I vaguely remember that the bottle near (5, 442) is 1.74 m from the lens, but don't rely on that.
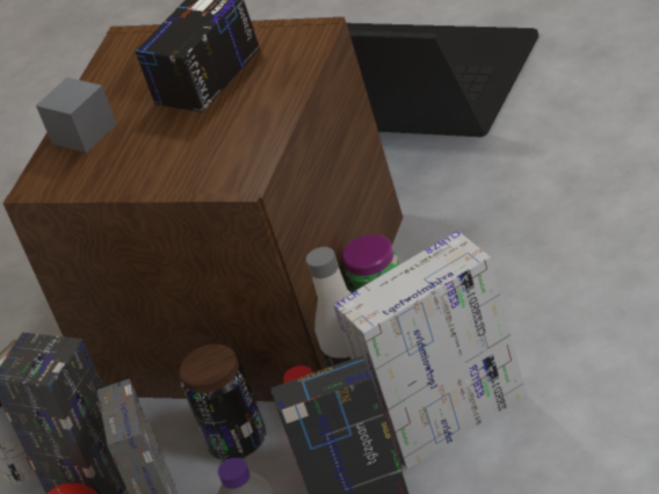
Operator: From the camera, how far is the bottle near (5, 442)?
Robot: 2.21 m
